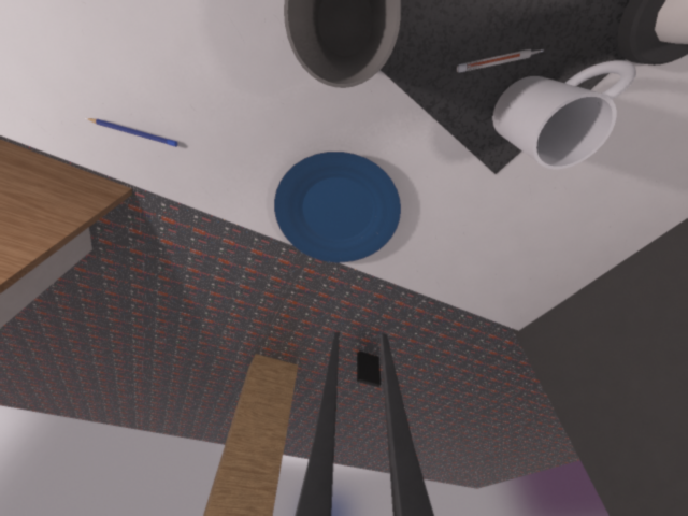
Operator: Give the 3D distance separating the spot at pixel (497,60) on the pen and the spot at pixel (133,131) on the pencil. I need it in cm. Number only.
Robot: 44.2
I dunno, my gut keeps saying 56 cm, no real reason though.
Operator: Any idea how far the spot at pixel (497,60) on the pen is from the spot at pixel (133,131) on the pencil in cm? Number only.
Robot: 44.2
